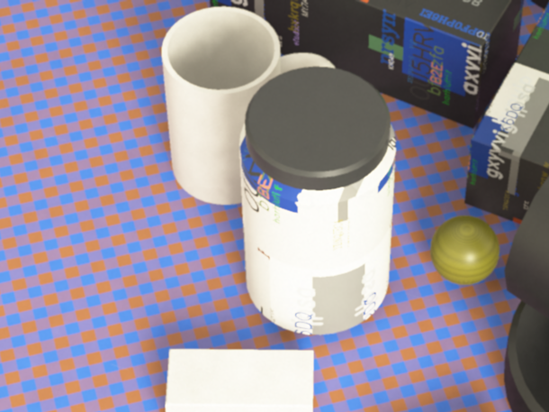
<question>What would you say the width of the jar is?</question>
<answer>79 millimeters.</answer>
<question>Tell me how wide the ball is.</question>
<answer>39 millimeters.</answer>
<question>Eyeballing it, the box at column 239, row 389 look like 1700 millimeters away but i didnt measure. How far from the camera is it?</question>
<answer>1008 millimeters.</answer>
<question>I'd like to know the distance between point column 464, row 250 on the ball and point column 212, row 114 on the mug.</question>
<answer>161 millimeters.</answer>
